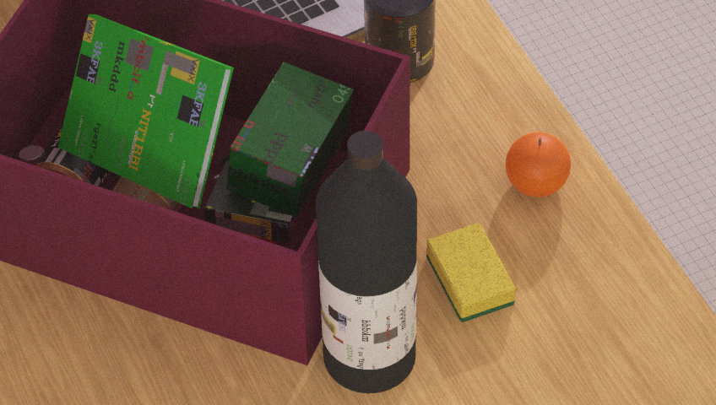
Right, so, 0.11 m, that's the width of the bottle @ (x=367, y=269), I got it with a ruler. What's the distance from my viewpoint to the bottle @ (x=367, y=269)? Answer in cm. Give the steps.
Physical size ≈ 11.0 cm (as stated)
Endpoints: (318, 261), (416, 261)
Apparent size = 416 − 318 = 98 px
Focal length ≈ 2090 px
Distance from the camera = focal length × physical size ÷ apparent size = 2090 × 11.0 ÷ 98 = 234.6 cm
